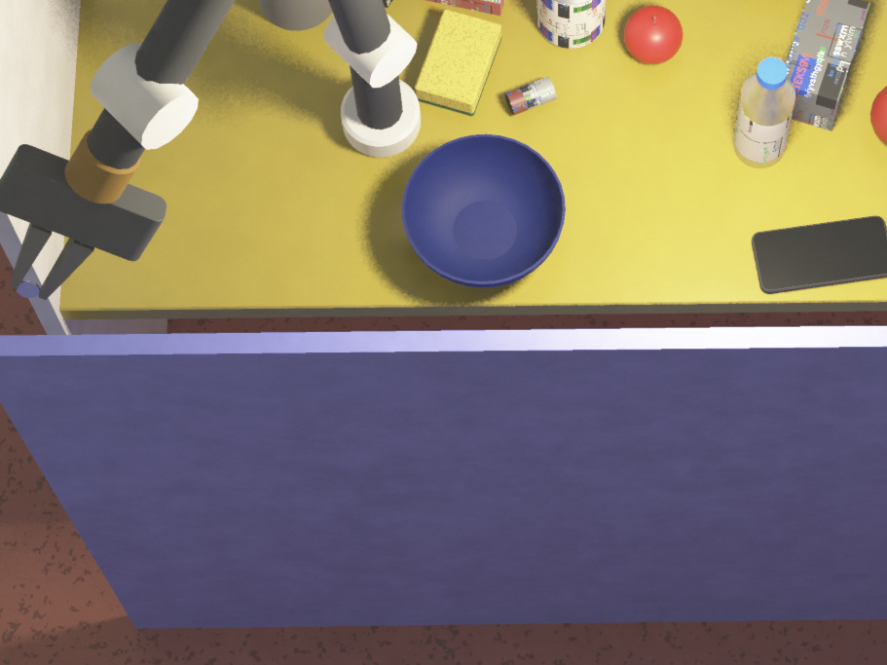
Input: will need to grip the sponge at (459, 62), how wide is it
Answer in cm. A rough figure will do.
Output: Around 7 centimeters
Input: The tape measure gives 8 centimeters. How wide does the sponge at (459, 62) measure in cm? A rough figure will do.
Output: 8 centimeters
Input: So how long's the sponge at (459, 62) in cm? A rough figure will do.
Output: Around 13 centimeters
